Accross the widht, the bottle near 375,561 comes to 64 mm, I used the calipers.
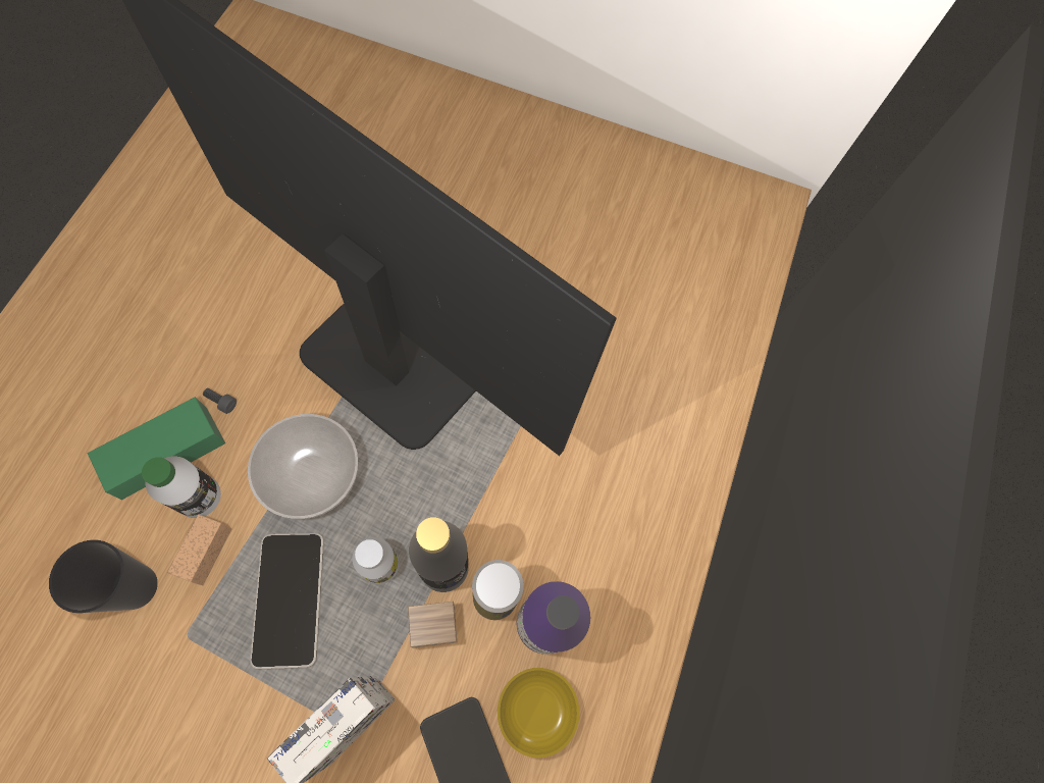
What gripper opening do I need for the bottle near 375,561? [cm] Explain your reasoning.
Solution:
Physical size = 6.4 cm, as given
Answer: 6.4 cm
